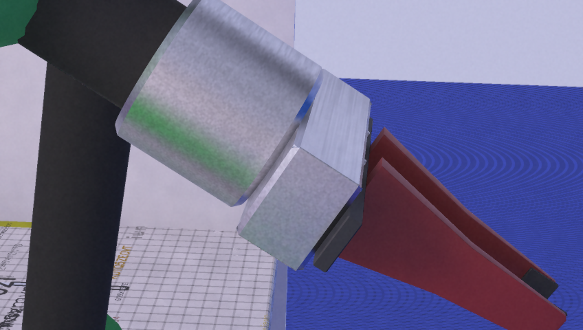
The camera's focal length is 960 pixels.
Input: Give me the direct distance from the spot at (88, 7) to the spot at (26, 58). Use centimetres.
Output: 76.1
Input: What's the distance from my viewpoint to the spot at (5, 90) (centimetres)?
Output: 109.7
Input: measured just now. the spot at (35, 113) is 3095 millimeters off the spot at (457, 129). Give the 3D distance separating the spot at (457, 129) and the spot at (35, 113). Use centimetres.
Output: 309.5
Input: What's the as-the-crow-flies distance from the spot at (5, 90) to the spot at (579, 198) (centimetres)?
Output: 257.8
